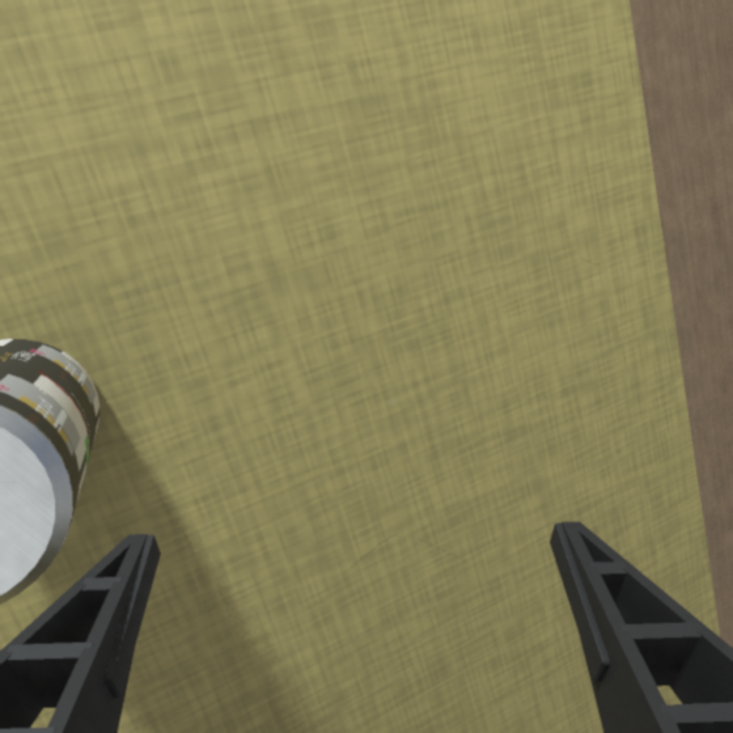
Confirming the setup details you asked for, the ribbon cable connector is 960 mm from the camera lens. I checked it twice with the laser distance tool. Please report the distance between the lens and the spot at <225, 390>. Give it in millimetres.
305
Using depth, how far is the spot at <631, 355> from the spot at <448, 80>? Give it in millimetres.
206
